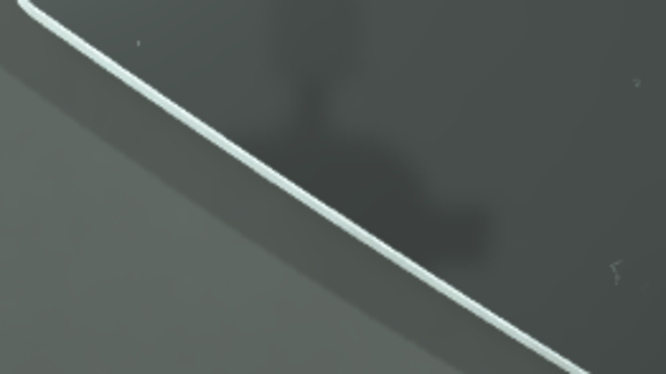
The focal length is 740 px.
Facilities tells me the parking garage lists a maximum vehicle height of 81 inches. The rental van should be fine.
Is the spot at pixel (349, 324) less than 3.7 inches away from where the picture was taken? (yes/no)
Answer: No
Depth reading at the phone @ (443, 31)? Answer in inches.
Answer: Roughly 4.4 inches
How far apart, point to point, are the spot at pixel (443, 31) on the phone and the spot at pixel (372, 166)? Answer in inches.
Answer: Roughly 0.9 inches
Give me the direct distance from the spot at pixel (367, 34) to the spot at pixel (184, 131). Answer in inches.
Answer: Roughly 1.4 inches
